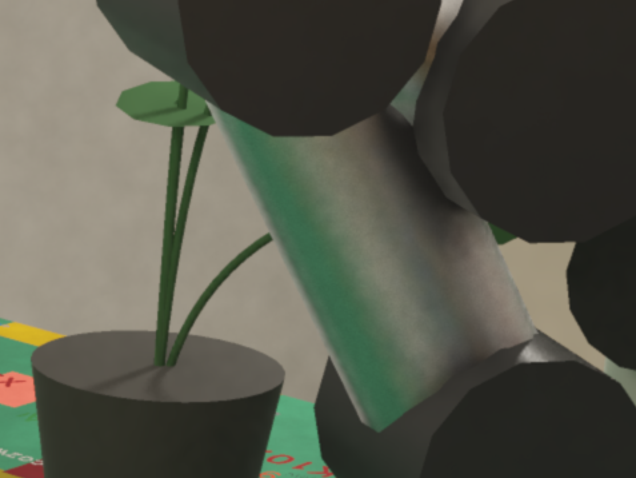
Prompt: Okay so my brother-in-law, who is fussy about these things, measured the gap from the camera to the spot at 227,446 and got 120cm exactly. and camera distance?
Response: 120cm

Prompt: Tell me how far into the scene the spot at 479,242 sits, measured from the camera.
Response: 105.6cm

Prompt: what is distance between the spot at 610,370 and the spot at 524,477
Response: 24.4cm

